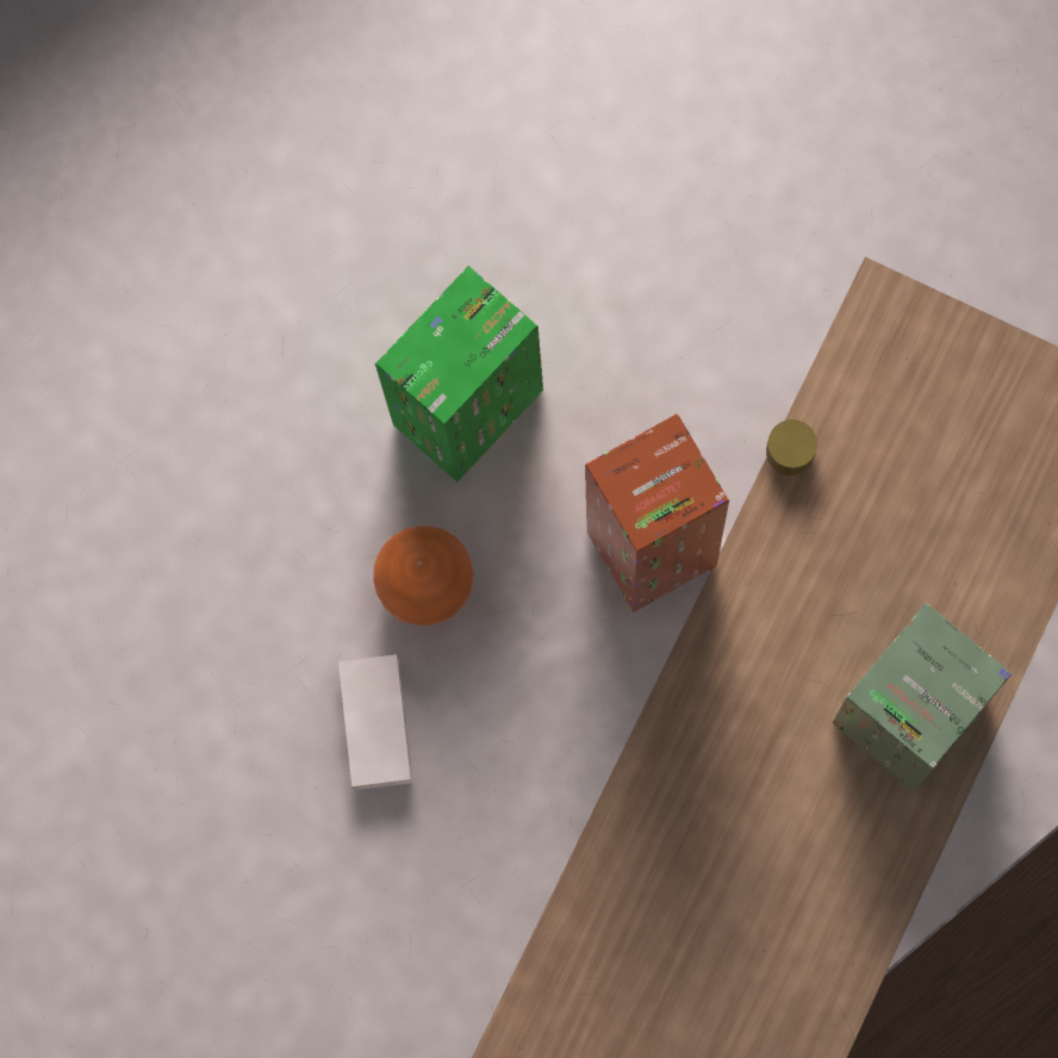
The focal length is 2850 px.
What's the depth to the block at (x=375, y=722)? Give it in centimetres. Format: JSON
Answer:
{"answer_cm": 191}
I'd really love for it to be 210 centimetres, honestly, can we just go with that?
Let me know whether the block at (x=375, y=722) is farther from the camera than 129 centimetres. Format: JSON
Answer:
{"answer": true}
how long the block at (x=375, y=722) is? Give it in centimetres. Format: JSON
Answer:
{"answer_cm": 9}
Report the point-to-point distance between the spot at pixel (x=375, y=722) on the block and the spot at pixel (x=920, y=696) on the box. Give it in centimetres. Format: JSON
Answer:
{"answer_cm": 37}
